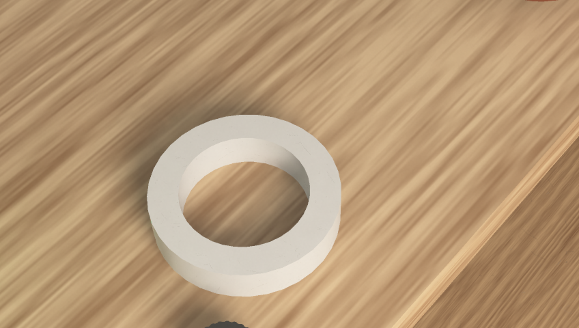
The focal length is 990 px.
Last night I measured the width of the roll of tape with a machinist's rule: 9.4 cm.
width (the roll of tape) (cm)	9.4
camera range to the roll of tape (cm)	46.2
